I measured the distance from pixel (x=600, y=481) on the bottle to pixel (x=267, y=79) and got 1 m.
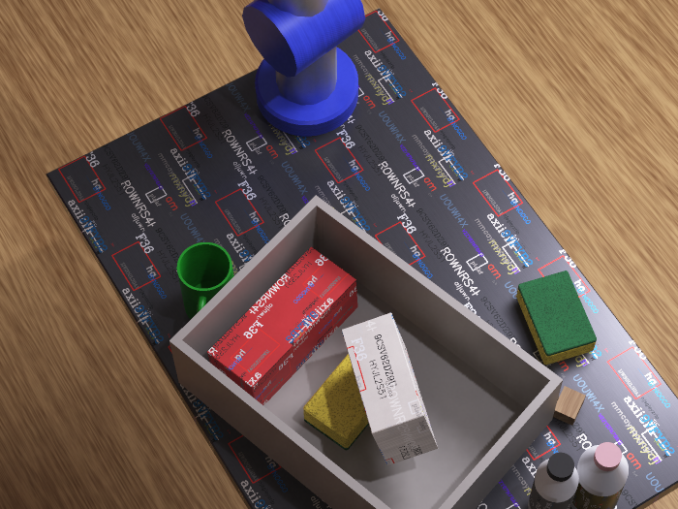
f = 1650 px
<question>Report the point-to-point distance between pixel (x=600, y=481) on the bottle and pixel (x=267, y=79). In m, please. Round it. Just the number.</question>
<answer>1</answer>
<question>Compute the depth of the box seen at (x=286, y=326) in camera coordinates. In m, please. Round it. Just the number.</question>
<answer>2.8</answer>
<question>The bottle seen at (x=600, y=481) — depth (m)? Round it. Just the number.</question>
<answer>2.6</answer>
